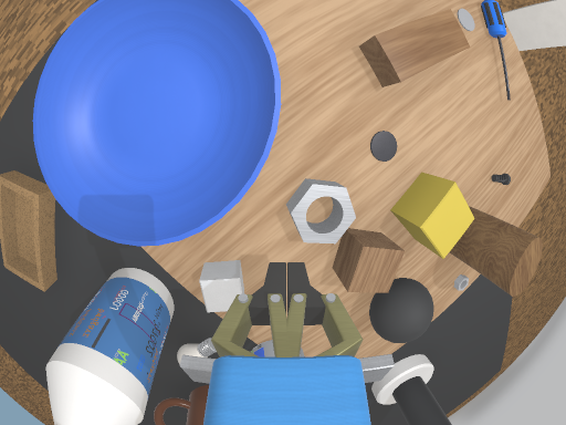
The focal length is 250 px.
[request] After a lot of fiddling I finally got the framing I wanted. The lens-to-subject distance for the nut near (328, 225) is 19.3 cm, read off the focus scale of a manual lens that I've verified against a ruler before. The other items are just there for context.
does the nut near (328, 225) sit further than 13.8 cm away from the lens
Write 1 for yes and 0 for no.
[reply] 1
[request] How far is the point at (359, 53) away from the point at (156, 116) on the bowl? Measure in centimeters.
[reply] 16.3
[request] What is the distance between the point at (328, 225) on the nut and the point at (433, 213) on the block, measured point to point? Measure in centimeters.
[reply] 8.2
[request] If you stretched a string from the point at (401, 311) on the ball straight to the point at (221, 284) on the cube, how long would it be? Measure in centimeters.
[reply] 14.7
